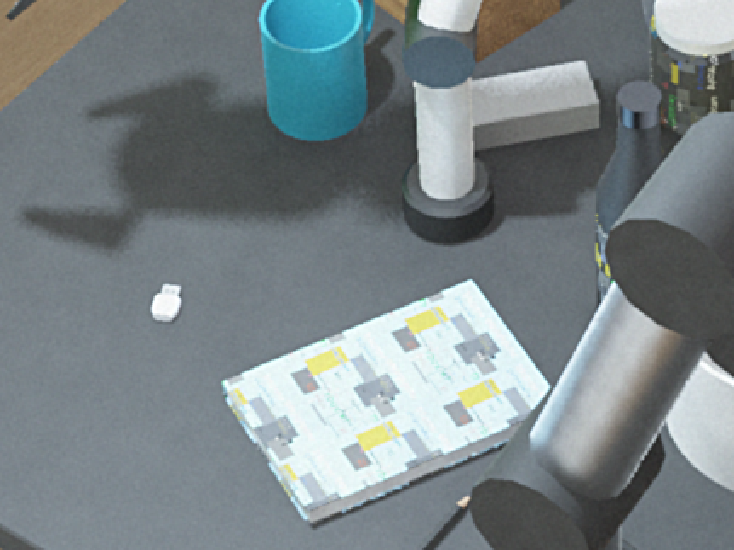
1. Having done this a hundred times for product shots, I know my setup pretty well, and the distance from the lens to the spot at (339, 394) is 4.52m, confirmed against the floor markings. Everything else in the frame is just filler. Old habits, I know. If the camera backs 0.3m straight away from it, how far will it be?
Going by the figure you gave, it's 4.82m.
